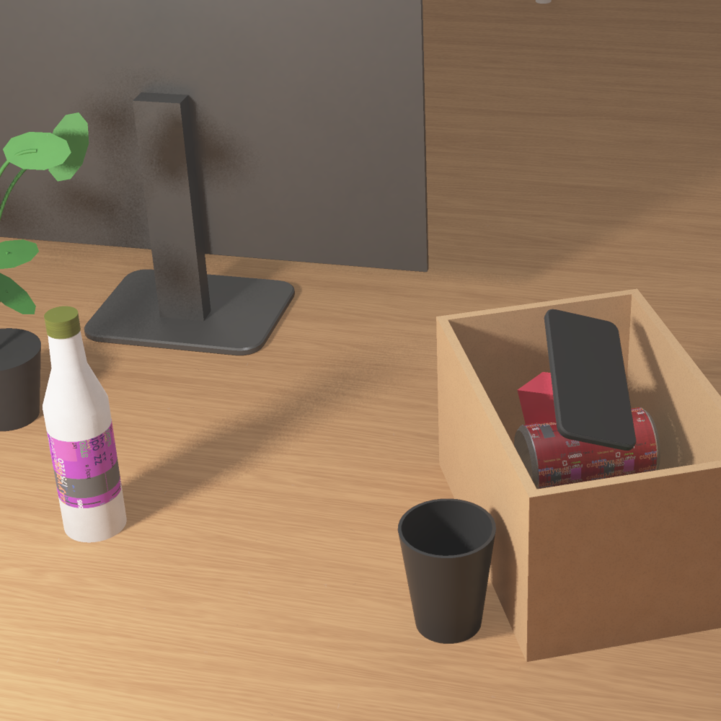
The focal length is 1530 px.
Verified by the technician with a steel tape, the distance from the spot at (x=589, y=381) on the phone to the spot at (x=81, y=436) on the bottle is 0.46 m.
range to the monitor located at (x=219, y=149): 1.69 m
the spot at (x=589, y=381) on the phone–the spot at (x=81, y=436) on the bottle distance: 0.46 m
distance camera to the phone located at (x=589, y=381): 1.36 m
